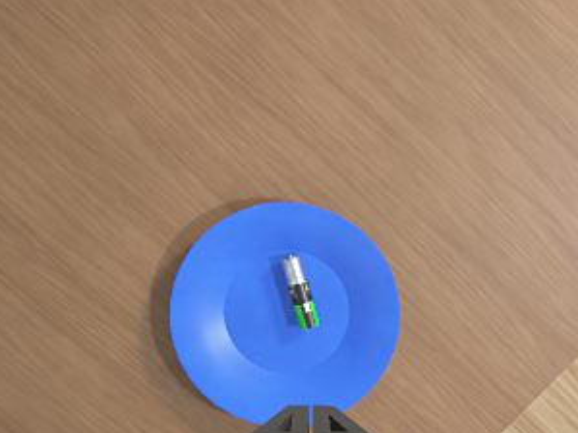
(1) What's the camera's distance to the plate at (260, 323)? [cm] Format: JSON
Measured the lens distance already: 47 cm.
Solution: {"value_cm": 47}
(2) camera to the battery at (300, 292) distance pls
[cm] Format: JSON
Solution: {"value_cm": 45.2}
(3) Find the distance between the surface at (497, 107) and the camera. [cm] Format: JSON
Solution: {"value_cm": 45.4}
